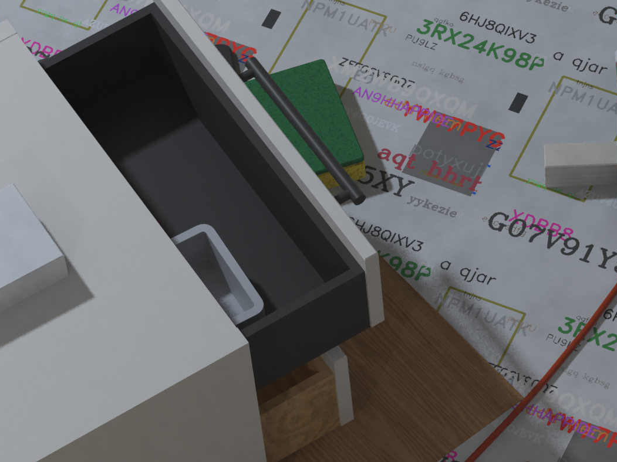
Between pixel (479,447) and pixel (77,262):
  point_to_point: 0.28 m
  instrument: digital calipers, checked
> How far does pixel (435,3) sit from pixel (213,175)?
0.26 m
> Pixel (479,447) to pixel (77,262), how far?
0.28 m
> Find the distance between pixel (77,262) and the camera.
2.07 m
